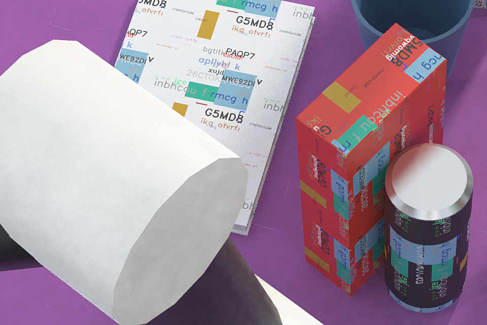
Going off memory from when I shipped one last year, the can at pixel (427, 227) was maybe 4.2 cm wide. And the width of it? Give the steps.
Distance from the camera ≈ 124.9 cm
Edges: (385, 227), (470, 228)
Span in the image = sqrt((470 - 385)^2 + (228 - 227)^2) = 85 px
Focal length ≈ 2040 px
Actual span = distance from the camera * span in the image / focal length = 124.9 * 85 / 2040 = 5.2 cm
